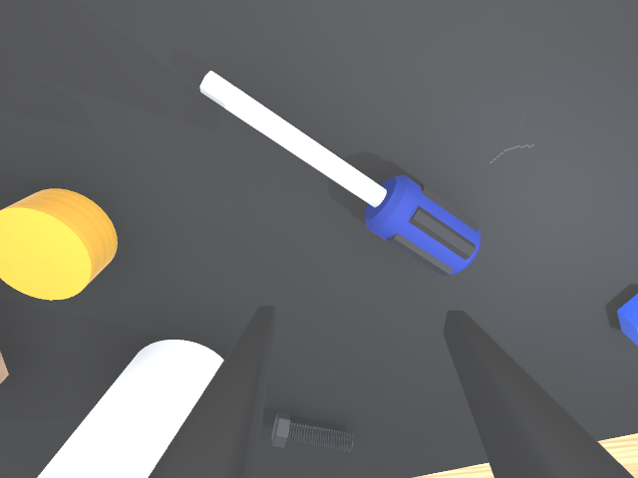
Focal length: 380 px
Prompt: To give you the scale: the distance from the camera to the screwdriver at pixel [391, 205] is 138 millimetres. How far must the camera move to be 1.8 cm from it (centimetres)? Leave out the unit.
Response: 12

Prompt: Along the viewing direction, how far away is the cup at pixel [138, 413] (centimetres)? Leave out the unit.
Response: 15.1

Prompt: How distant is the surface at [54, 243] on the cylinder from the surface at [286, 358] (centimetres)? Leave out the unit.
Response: 12.1

